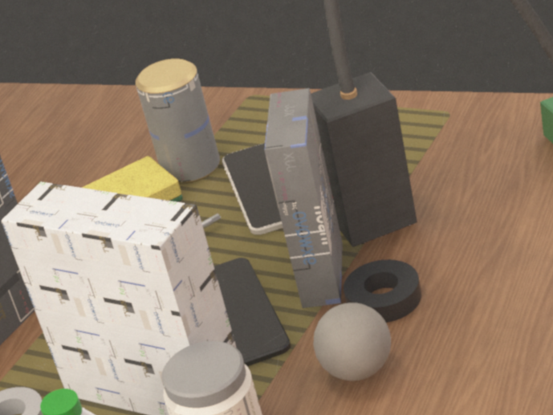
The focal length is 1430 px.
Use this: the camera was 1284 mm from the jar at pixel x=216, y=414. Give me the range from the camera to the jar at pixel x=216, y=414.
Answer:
1284 mm
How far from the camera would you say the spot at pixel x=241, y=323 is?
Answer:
1529 mm
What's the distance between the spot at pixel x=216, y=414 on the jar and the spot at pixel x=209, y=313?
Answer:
124 mm
